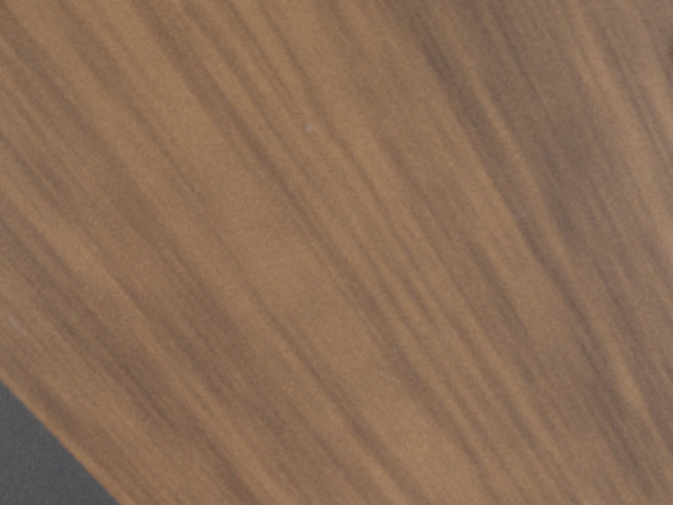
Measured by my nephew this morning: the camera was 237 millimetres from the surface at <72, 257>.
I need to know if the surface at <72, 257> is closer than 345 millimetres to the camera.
Yep.
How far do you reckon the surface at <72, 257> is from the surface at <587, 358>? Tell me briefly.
Straight line: 124 millimetres.
